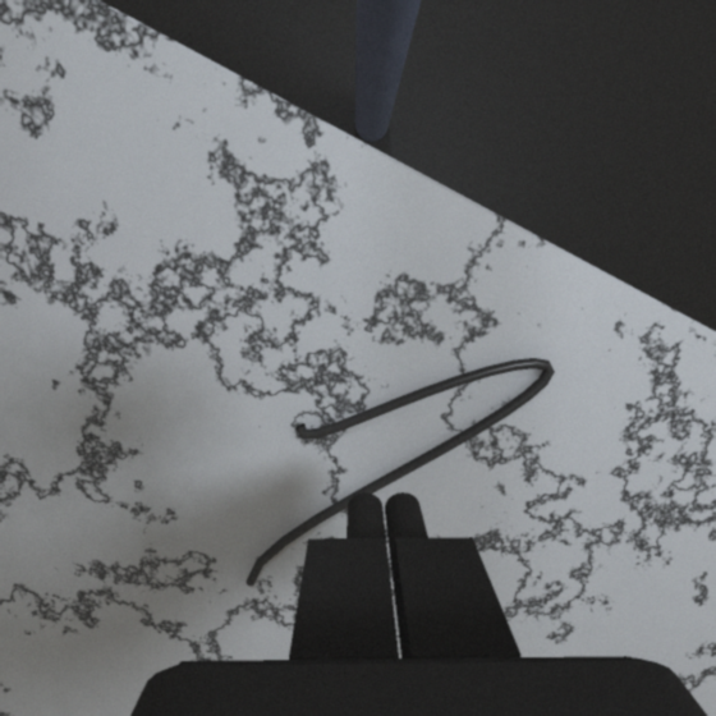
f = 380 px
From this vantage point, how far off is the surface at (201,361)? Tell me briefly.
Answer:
22 centimetres, roughly.
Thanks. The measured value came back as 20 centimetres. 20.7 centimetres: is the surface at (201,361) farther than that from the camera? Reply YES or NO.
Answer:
NO
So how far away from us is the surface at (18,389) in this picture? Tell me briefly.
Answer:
It's 20.3 centimetres away.
